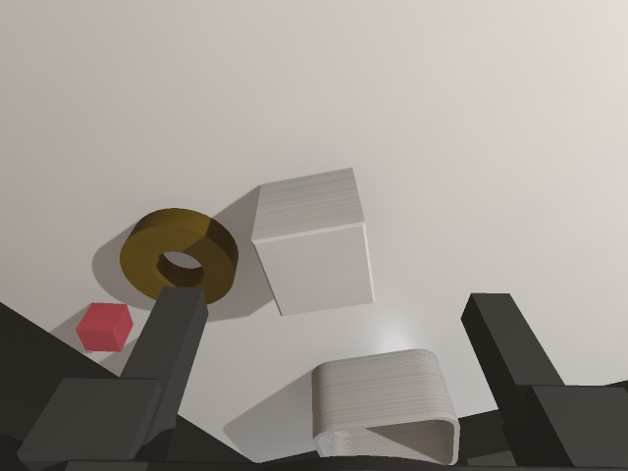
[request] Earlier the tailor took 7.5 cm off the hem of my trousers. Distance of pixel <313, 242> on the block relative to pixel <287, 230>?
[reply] 1.4 cm
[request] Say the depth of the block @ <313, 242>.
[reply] 16.7 cm
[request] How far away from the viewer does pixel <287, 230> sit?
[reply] 16.8 cm
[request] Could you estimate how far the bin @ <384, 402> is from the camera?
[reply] 28.7 cm
